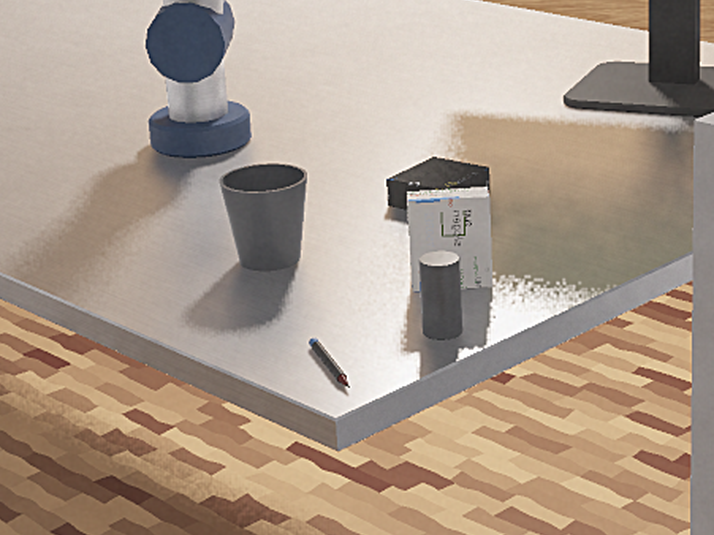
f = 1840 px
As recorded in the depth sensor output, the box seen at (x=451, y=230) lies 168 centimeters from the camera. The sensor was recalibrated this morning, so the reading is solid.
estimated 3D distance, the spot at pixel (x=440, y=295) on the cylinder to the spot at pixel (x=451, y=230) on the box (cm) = 11
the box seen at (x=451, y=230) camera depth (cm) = 168
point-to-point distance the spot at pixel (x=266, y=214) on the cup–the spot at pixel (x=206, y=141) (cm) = 38
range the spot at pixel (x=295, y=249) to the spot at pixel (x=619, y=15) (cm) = 272
